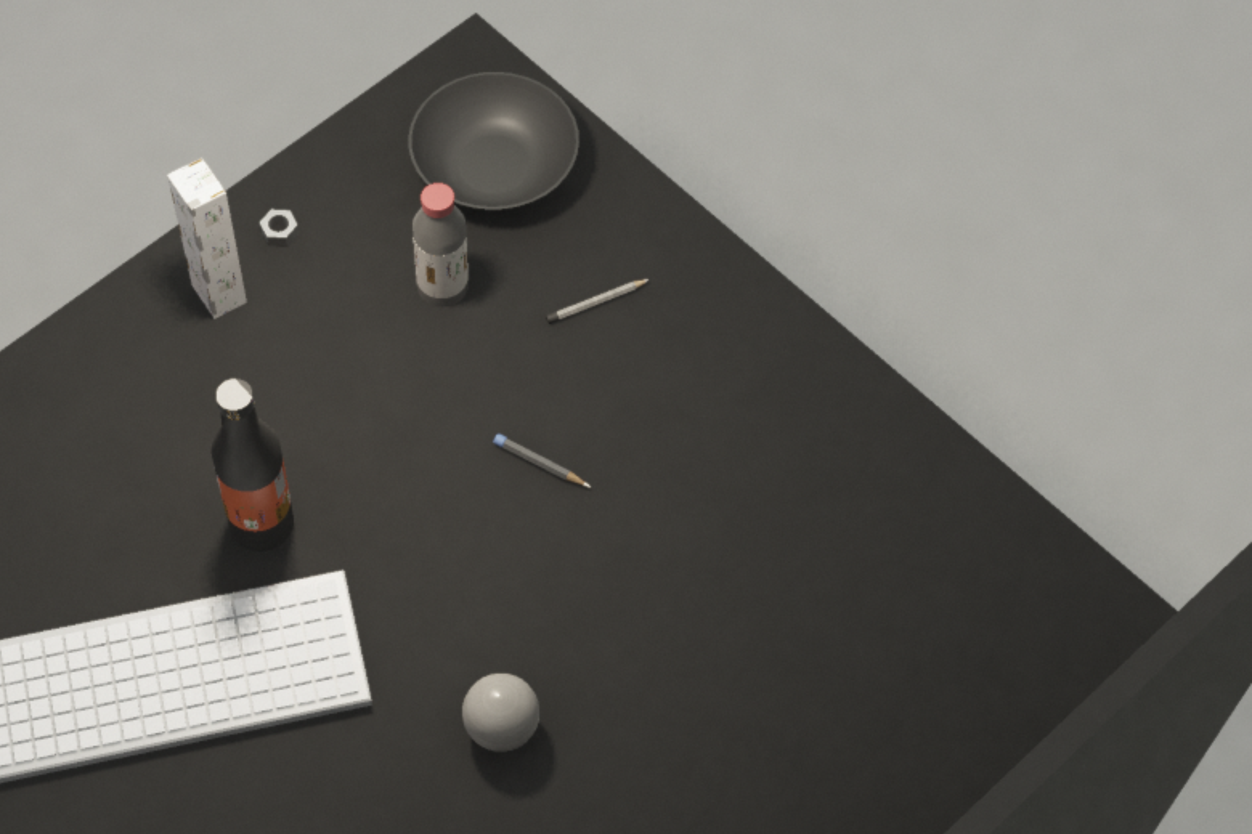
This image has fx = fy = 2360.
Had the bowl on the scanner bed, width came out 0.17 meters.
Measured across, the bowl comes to 0.17 meters.
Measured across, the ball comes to 0.07 meters.
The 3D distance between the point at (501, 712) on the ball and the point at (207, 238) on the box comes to 0.53 meters.
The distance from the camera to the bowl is 2.41 meters.
